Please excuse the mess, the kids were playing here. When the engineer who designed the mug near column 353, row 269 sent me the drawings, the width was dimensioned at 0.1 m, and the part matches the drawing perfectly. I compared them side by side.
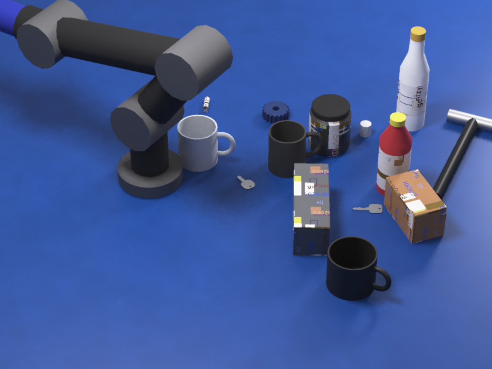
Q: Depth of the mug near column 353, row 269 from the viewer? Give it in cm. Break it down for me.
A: True span ~ 10.0 cm (your figure)
Edge pixels: (326, 277), (376, 259)
Span in pixels = sqrt((376 - 326)**2 + (277 - 259)**2) = 53 px
Focal length ~ 1450 px
Depth = focal length * true span / span in pixels = 1450 * 10.0 / 53 = 273.6 cm
